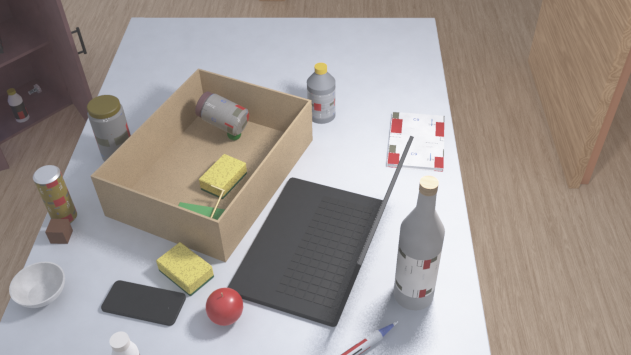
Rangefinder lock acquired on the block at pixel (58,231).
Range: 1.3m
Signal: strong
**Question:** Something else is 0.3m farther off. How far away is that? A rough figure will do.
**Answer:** 1.6m

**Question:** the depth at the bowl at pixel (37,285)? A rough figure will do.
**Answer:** 1.2m

